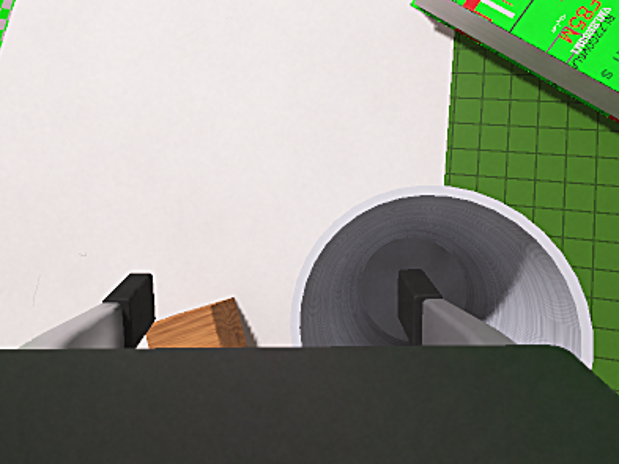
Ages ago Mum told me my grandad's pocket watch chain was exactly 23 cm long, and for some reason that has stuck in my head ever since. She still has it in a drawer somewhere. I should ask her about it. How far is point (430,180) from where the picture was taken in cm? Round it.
Around 26 cm.
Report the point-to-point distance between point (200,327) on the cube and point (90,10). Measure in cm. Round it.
Around 22 cm.
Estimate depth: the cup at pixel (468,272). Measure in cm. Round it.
Around 24 cm.
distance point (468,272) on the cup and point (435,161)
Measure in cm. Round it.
Around 6 cm.
